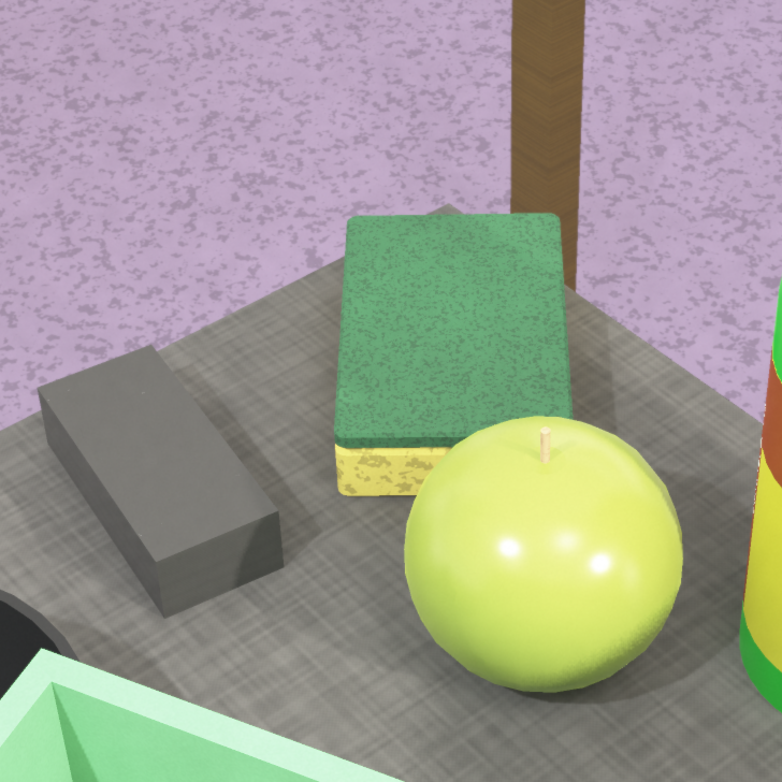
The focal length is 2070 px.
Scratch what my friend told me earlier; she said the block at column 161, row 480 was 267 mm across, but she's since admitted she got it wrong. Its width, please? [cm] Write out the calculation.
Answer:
Depth: about 59.9 cm
Endpoints: (99, 518), (221, 436)
Size in pixels = sqrt((221 - 99)^2 + (518 - 436)^2) = 147 px
True size = depth * size in pixels / focal length = 59.9 * 147 / 2070 = 4.3 cm
